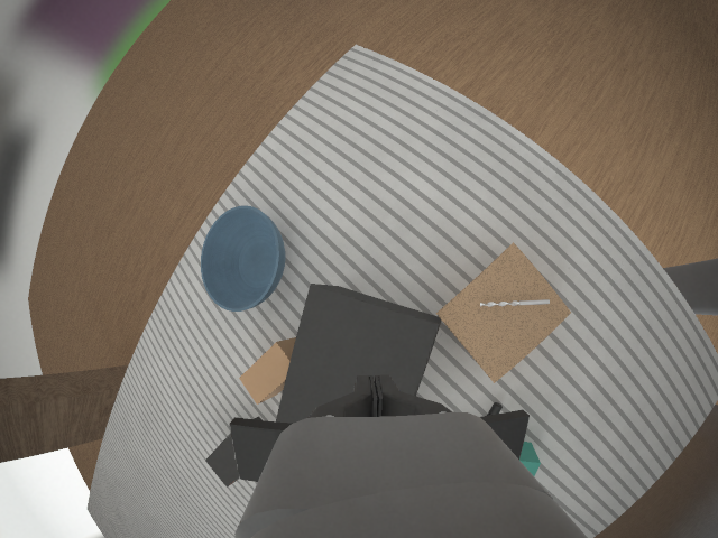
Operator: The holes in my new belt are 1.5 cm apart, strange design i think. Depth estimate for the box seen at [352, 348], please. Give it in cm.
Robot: 22.7 cm
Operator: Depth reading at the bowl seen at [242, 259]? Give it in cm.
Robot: 34.1 cm
